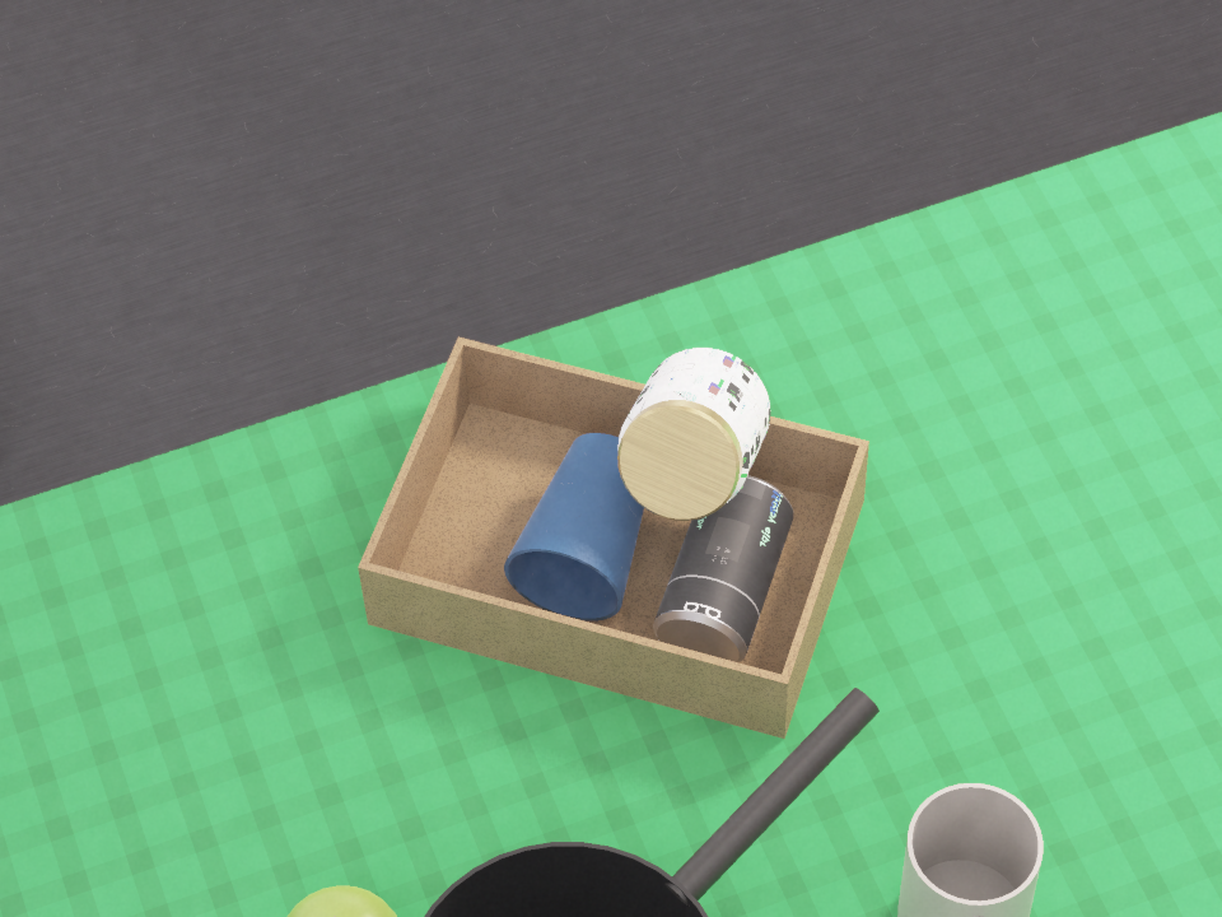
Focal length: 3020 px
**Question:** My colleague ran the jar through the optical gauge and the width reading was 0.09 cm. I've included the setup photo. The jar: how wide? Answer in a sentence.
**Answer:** Roughly 0.09 m. The 0.09 cm figure must have the wrong number or unit.

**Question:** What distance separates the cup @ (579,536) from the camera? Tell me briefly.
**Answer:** 2.02 m, roughly.

